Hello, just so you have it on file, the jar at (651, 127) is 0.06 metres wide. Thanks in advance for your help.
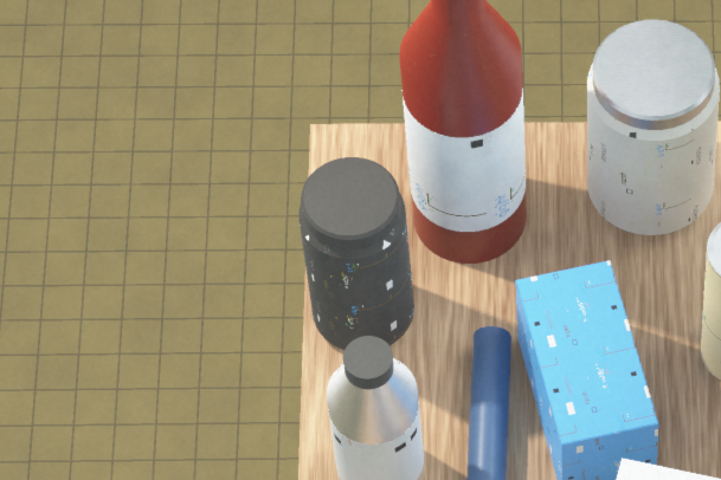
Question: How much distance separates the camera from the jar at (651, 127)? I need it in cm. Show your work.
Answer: Real size = 6.0 cm (given)
Endpoints: (587, 127), (716, 127)
Size in the image = 716 - 587 = 129 px
Focal length ≈ 3250 px
Distance from the camera = focal length * real size / size in the image = 3250 * 6.0 / 129 = 151.2 cm
